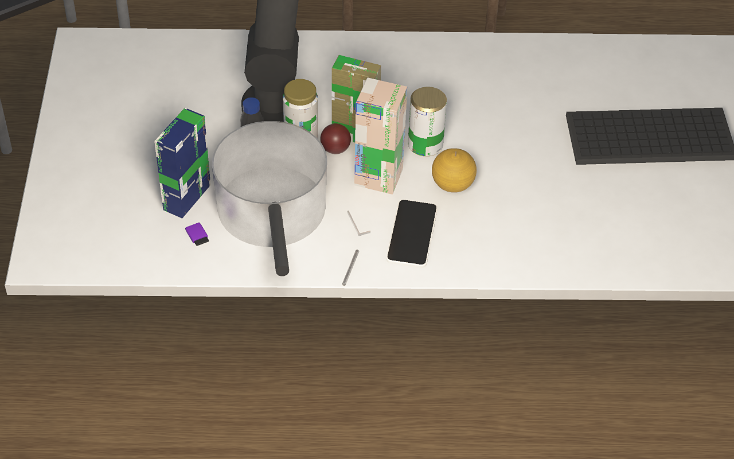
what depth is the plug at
The distance between the lens and the plug is 8.5 feet.
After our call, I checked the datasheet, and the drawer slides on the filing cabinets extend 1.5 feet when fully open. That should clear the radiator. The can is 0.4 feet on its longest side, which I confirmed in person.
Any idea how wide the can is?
The true width of the can is 0.2 feet.
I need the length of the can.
The span of the can along its longest direction is 0.4 feet.
